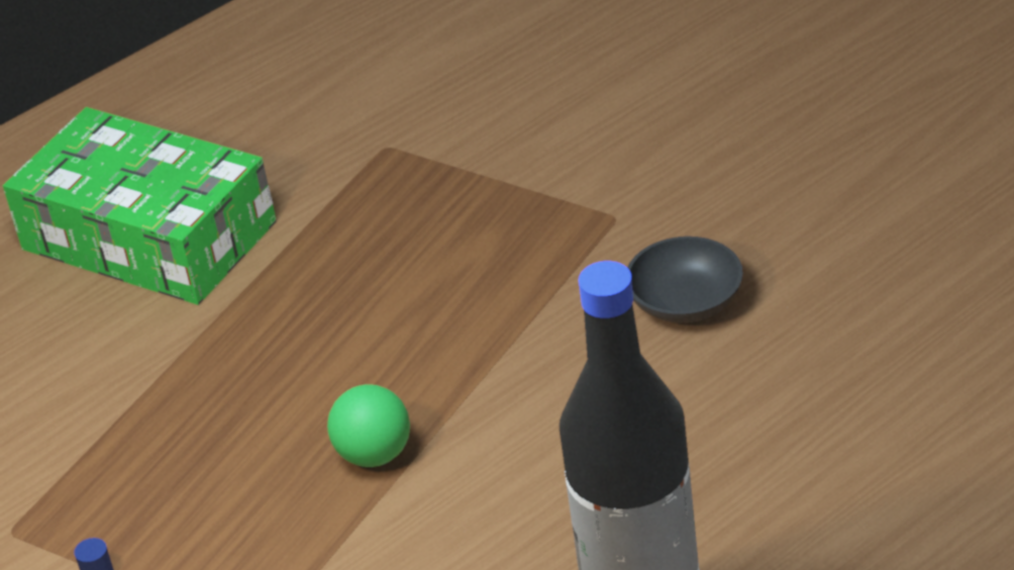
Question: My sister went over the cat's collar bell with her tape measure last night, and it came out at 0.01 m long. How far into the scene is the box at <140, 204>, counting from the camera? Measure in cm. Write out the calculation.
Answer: Real size: about 18.6 cm
Edge pixels: (24, 166), (259, 240)
Apparent size = sqrt((259 - 24)^2 + (240 - 166)^2) = 246 px
Focal length: about 2650 px
Distance = focal length * real size / apparent size = 2650 * 18.6 / 246 = 200.4 cm
